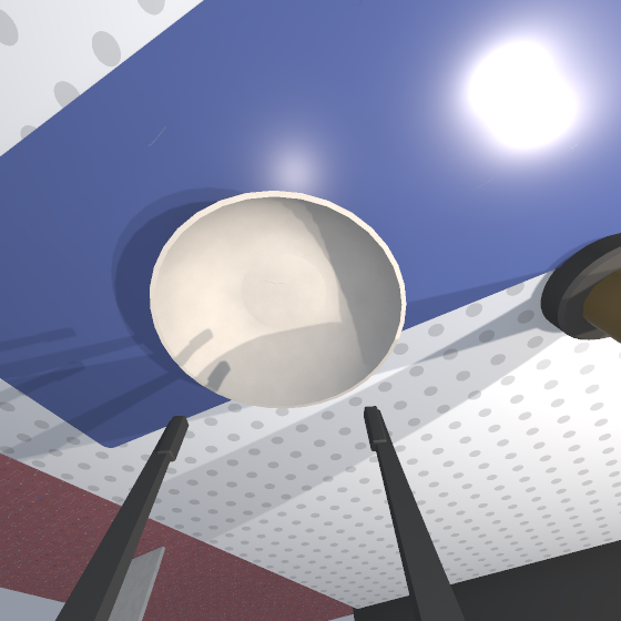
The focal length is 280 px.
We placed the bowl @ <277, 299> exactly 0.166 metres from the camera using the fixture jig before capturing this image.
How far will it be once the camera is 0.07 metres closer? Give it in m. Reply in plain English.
That would be 0.096 metres.
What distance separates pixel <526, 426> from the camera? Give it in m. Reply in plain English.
The depth is 0.244 metres.
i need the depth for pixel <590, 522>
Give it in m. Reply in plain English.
0.348 metres.
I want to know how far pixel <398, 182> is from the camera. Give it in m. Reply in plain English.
It's 0.138 metres away.
